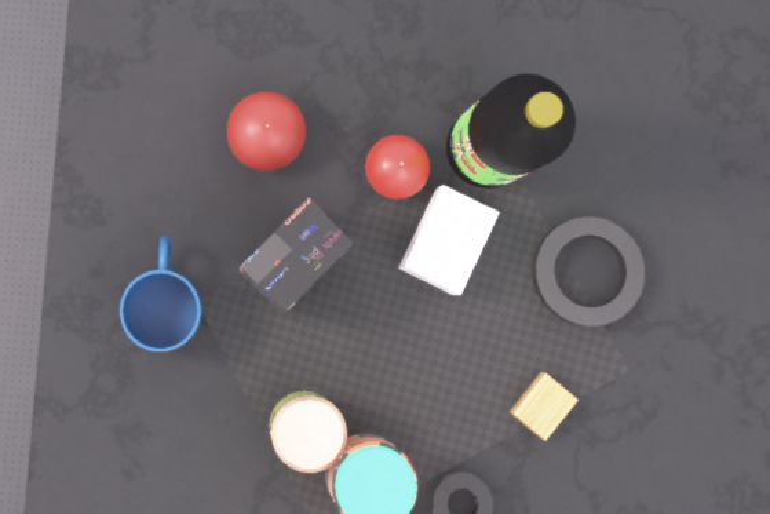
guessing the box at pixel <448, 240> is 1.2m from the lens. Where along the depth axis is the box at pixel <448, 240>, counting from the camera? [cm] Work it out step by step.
Physical size ≈ 6.7 cm
Opposite edges: (419, 226), (478, 254)
Apparent size = sqrt((478 - 419)^2 + (254 - 226)^2) = 65 px
Focal length ≈ 1500 px
Distance from the camera = focal length * physical size / apparent size = 1500 * 6.7 / 65 = 154.6 cm
